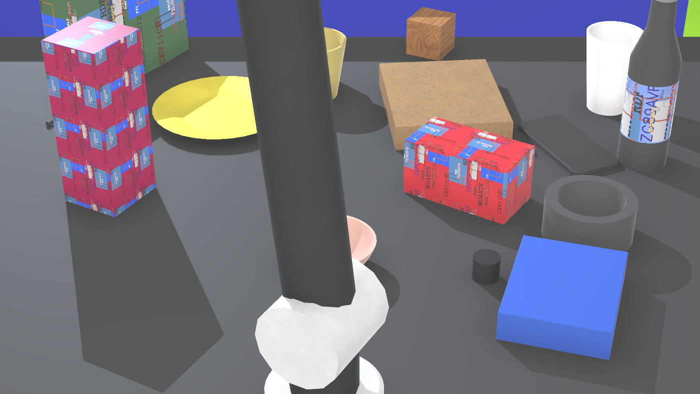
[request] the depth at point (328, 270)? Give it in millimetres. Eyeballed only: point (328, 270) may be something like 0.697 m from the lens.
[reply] about 947 mm
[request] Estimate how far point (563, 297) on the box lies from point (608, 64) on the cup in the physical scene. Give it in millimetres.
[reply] about 460 mm
